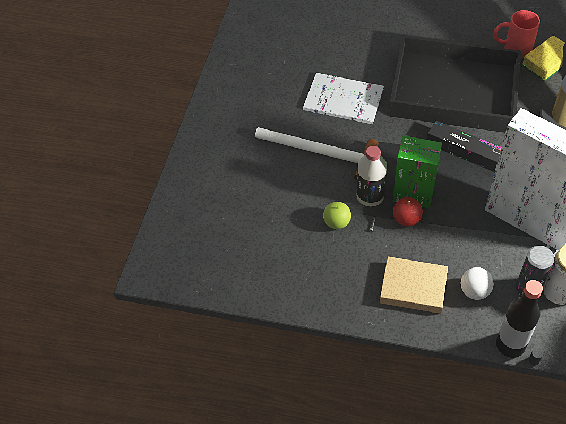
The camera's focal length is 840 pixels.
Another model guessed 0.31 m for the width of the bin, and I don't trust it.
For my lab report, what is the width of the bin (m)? 0.3 m
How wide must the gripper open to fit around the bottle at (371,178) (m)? 0.06 m
